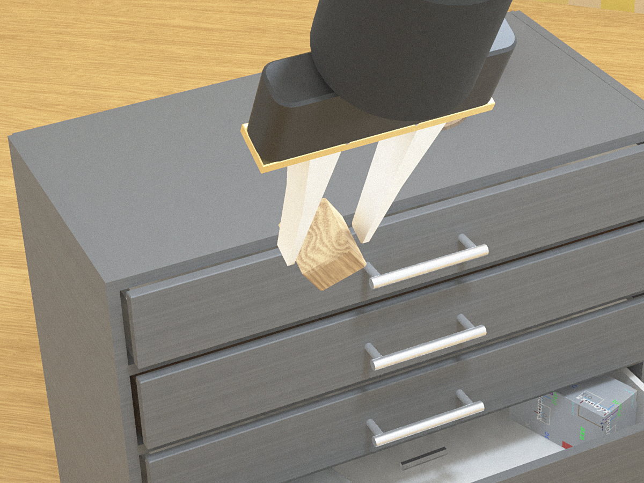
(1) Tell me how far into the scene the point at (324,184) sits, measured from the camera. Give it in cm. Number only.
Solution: 74.9
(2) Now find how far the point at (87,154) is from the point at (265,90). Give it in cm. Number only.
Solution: 104.6
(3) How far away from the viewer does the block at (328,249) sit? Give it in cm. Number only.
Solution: 80.8
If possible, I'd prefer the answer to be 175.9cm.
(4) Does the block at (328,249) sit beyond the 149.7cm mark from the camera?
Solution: Nope
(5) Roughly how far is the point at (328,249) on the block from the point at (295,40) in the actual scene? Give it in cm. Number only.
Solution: 224
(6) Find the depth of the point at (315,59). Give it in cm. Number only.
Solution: 68.1
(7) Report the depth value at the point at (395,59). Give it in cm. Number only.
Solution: 64.4
